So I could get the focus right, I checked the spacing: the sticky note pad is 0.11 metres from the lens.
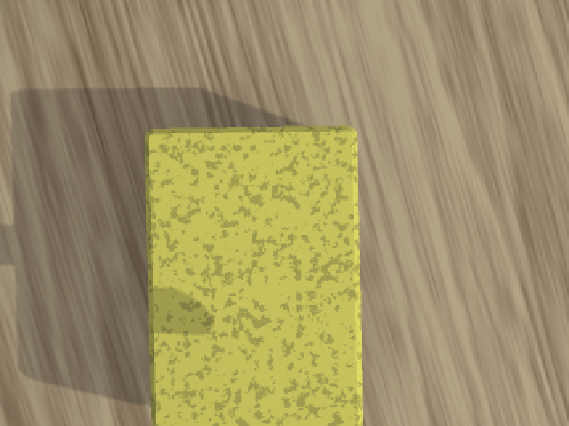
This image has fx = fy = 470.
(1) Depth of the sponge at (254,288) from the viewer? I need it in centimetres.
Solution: 14.6 centimeters from the camera.
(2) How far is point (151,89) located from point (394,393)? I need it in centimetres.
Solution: Looks like 14.3 centimeters.
